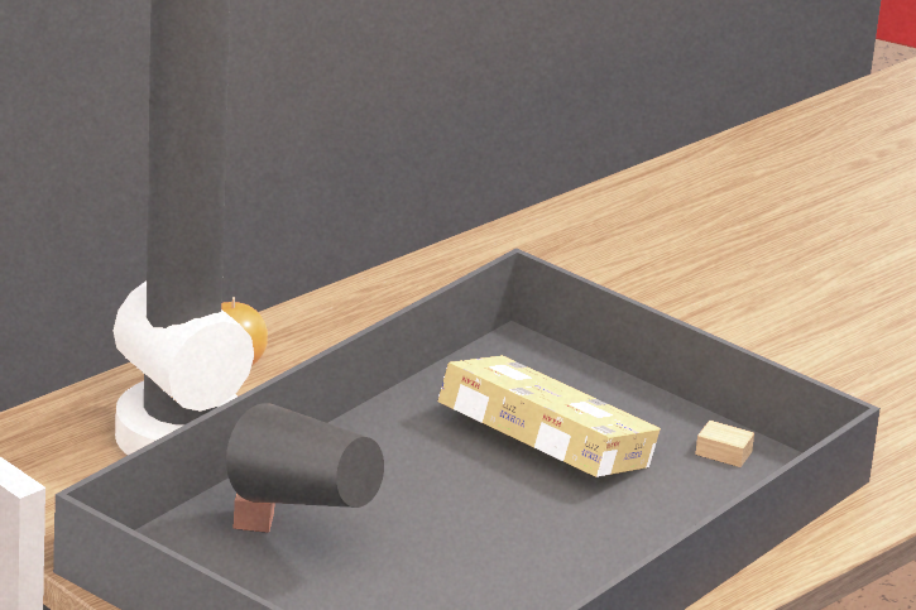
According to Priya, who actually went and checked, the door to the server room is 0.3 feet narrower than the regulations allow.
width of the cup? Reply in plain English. Somewhere near 0.2 feet.
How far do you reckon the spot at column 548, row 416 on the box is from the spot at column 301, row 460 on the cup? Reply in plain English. Straight line: 0.9 feet.
